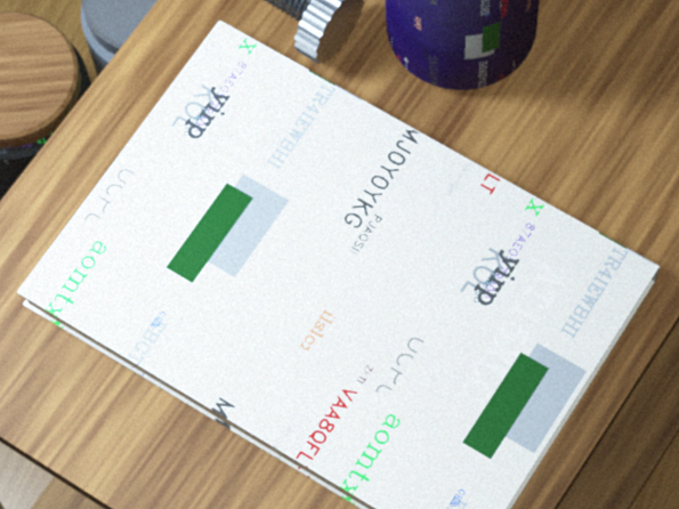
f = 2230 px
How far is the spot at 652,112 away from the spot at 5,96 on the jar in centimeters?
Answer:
approximately 39.3 centimetres
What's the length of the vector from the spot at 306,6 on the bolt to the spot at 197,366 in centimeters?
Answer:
approximately 17.3 centimetres
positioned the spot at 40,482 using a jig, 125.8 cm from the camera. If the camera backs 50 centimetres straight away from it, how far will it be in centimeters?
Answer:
175.8 centimetres
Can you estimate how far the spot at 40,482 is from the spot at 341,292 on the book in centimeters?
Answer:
approximately 37.1 centimetres
